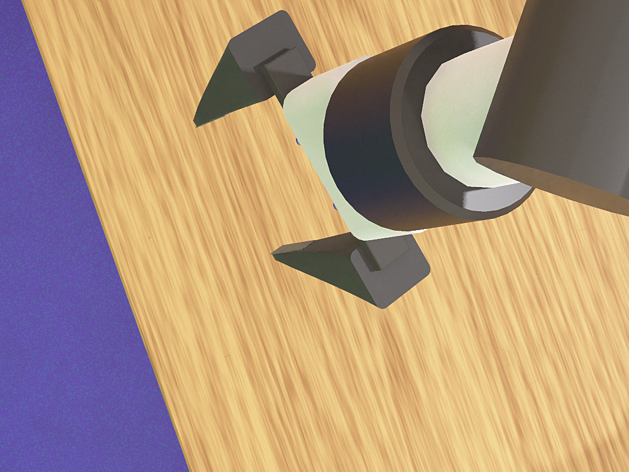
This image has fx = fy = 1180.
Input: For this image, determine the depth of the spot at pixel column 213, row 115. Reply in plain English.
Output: I'd say 59.6 centimetres.
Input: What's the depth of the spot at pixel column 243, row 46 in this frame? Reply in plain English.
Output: Maybe 52.4 centimetres.
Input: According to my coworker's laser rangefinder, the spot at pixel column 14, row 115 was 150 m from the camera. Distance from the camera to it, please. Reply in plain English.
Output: Roughly 145.7 centimetres. The 150 m figure must have the wrong number or unit.
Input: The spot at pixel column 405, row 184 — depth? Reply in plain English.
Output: About 43.4 centimetres.
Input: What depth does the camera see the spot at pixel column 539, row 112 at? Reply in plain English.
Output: Roughly 35.5 centimetres from the viewpoint.
